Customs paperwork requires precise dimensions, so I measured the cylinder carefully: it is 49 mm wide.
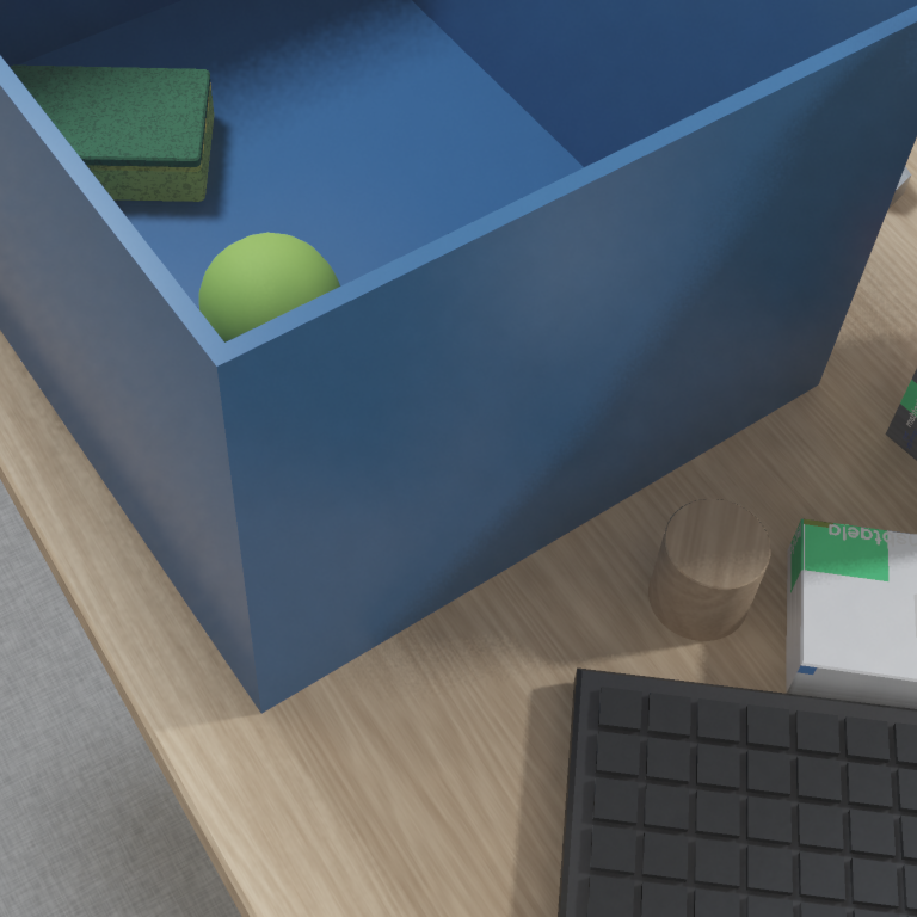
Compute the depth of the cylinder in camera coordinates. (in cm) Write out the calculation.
True size = 4.9 cm (given)
Opposite edges: (658, 553), (757, 586)
Size in the image = sqrt((757 - 658)^2 + (586 - 553)^2) = 104 px
Focal length: about 1520 px
Distance from the camera = focal length * true size / size in the image = 1520 * 4.9 / 104 = 71.6 cm
